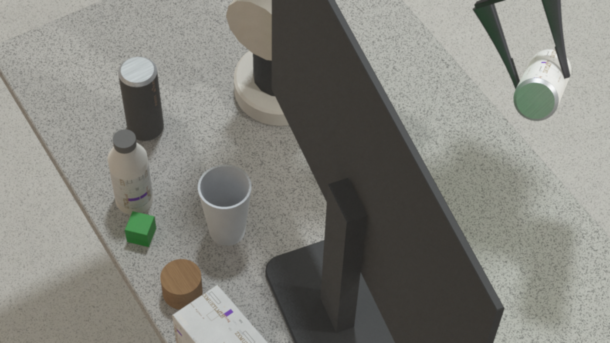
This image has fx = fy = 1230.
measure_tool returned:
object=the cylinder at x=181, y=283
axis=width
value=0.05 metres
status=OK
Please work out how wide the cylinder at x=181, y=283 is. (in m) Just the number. 0.05
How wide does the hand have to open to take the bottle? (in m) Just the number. 0.05
